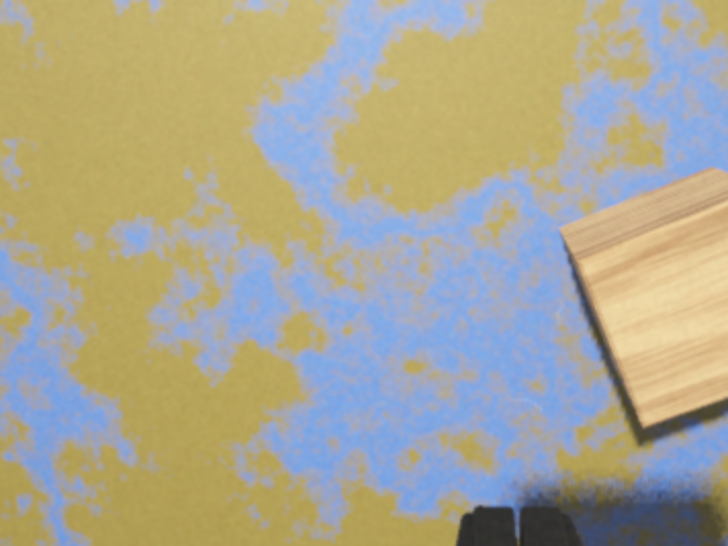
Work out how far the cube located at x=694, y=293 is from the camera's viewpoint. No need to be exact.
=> 0.19 metres
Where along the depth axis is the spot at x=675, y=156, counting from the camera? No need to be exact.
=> 0.22 metres
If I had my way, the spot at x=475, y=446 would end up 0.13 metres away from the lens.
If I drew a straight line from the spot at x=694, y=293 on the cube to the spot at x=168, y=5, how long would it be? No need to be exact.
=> 0.16 metres
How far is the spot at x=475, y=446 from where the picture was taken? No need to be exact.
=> 0.25 metres
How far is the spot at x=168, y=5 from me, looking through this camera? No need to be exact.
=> 0.23 metres
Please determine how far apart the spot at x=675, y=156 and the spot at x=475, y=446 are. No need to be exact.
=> 0.11 metres
